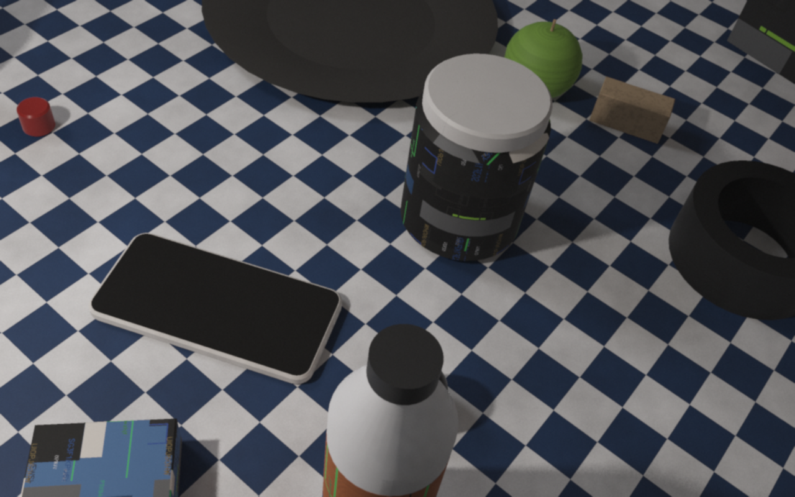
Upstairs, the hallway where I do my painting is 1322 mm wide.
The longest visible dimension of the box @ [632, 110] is 60 mm.
